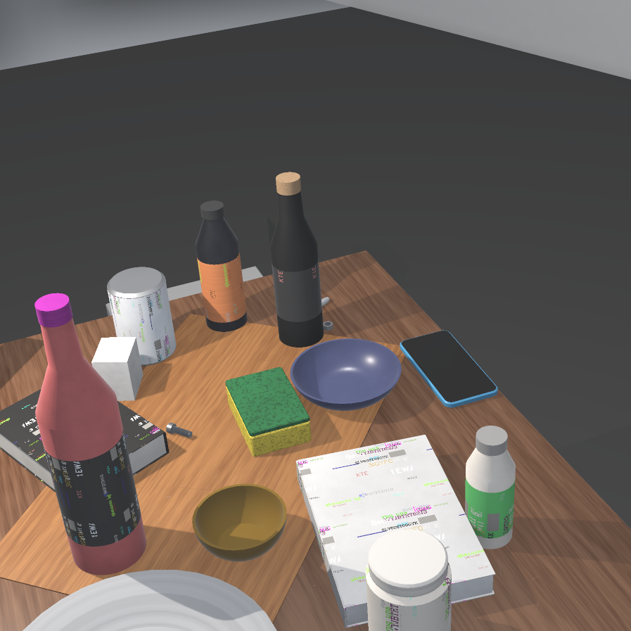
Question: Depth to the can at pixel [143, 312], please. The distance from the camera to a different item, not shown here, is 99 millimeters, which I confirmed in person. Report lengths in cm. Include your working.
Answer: True size ~ 7.1 cm
Edge pixels: (114, 321), (170, 310)
Size in the image = sqrt((170 - 114)**2 + (321 - 310)**2) = 57 px
Focal length ~ 1050 px
Distance = focal length * true size / size in the image = 1050 * 7.1 / 57 = 130.8 cm
